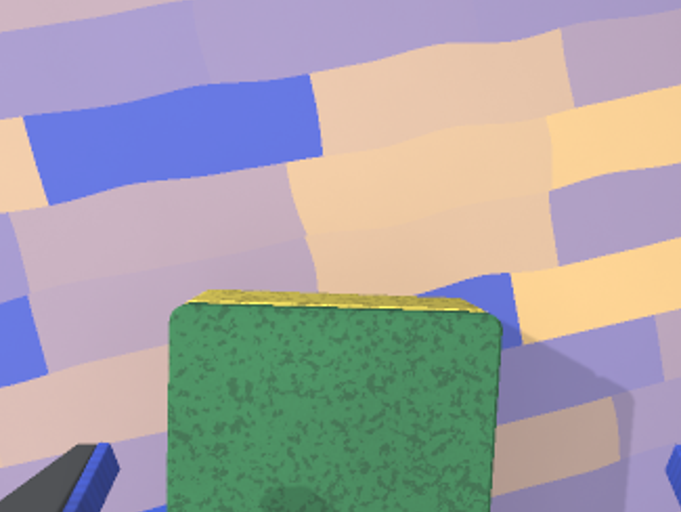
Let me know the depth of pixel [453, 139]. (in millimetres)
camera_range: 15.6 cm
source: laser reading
156 mm
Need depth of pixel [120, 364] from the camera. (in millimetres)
157 mm
